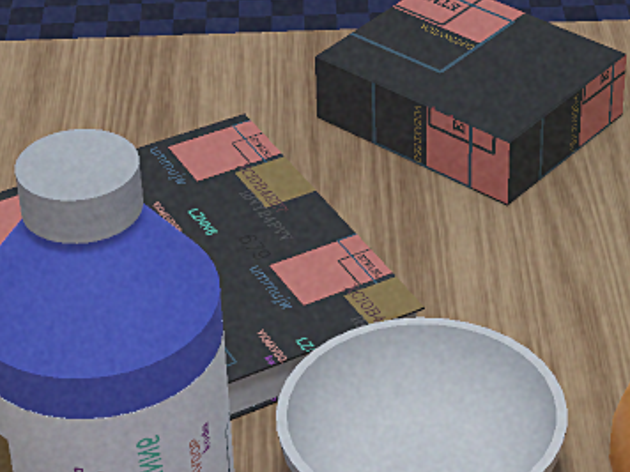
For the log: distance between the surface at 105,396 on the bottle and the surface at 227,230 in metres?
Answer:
The Euclidean distance from the surface at 105,396 on the bottle to the surface at 227,230 measures 0.18 metres.
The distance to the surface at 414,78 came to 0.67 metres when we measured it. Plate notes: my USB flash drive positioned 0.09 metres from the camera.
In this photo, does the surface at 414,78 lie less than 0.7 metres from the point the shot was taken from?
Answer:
Yes
